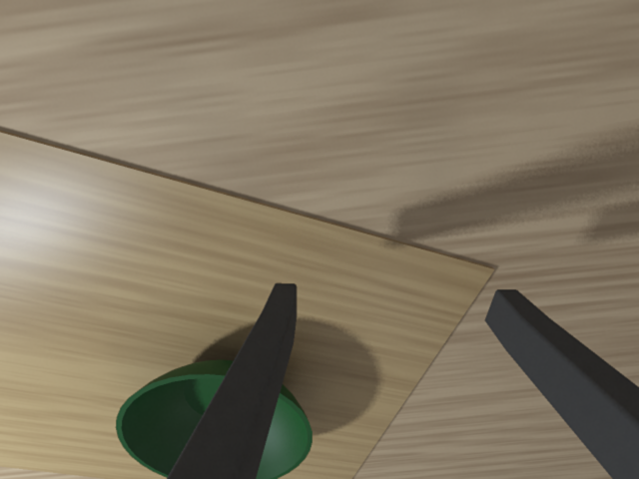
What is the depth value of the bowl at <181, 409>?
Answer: About 0.19 meters
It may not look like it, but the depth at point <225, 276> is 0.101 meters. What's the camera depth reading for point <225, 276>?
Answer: 0.101 meters
